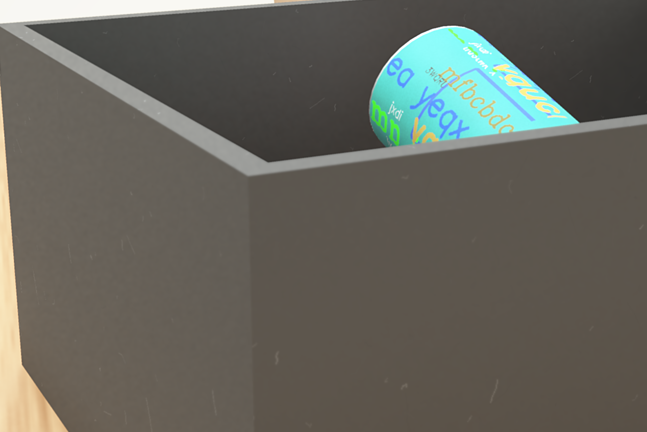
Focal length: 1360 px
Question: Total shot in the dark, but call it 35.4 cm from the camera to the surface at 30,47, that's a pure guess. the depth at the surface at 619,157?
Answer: 42.3 cm.

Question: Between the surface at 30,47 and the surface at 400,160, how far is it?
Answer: 24 cm.

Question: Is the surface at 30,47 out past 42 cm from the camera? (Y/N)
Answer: Y.

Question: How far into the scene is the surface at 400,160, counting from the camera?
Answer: 38.8 cm.

